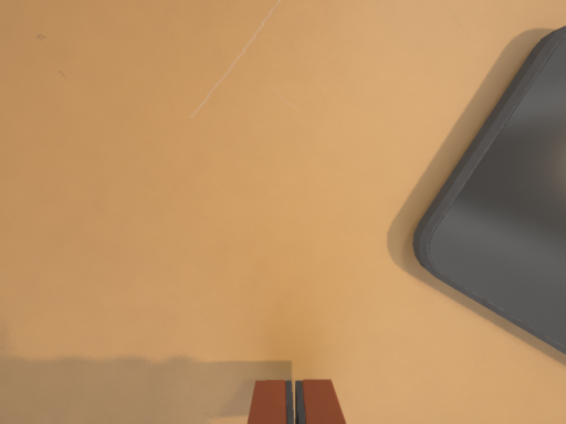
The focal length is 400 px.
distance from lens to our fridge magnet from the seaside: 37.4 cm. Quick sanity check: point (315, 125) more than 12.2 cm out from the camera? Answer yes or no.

No

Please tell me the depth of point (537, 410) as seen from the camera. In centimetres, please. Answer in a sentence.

The distance from the camera to point (537, 410) is 11.6 cm.

